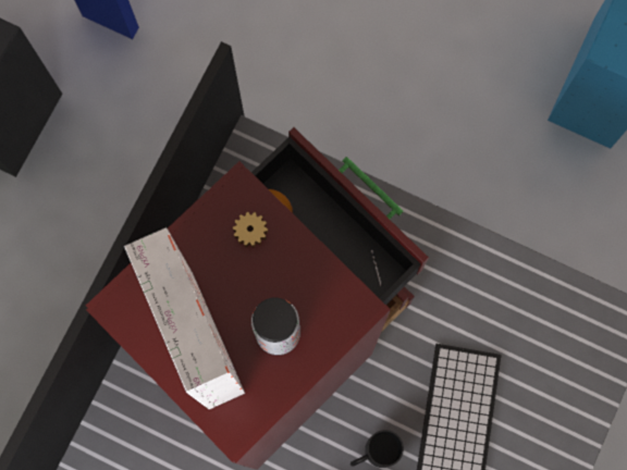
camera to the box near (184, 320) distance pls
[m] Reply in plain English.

Around 1.4 meters.

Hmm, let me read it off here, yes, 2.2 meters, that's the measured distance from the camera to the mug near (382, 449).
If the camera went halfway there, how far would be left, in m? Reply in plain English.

That would be 1.1 meters.

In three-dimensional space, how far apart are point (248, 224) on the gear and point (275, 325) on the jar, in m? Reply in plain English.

I get 0.21 meters.

